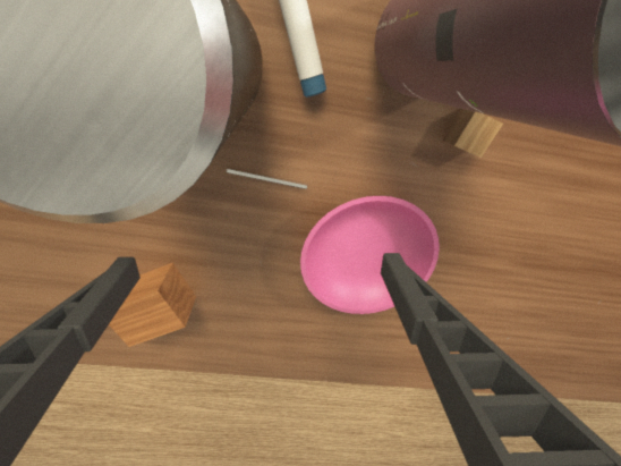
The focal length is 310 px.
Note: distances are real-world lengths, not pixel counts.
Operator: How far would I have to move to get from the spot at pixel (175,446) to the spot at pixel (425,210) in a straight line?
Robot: About 193.4 cm, straight-line.
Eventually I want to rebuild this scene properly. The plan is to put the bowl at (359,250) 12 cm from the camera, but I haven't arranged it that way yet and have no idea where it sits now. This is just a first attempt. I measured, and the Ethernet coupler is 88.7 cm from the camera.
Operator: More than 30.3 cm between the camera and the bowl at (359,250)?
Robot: No
